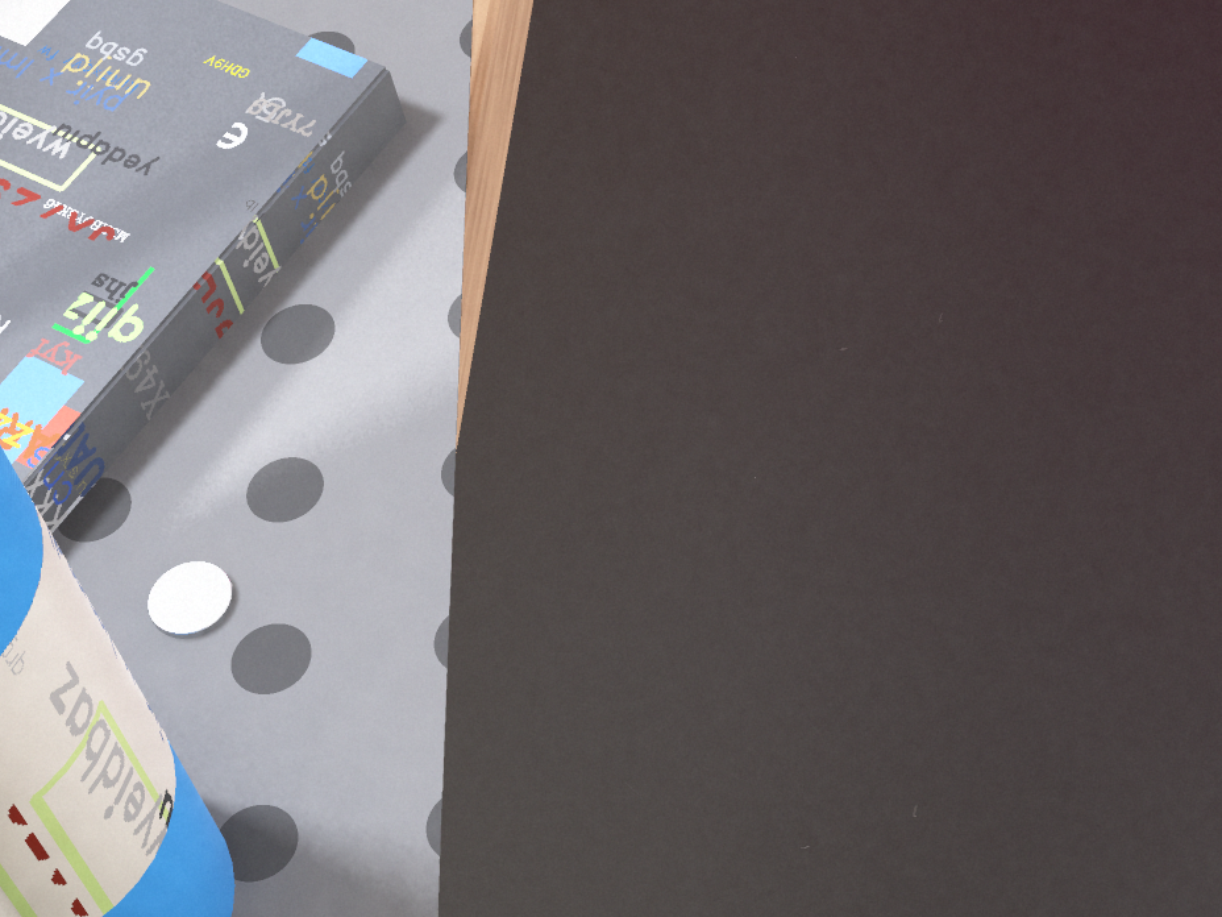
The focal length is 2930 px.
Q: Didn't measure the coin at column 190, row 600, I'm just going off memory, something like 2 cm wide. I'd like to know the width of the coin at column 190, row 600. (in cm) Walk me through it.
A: Depth: about 60.8 cm
Opposite edges: (151, 619), (230, 580)
Span in the image = sqrt((230 - 151)^2 + (619 - 580)^2) = 88 px
Real span = depth * span in the image / focal length = 60.8 * 88 / 2930 = 1.8 cm
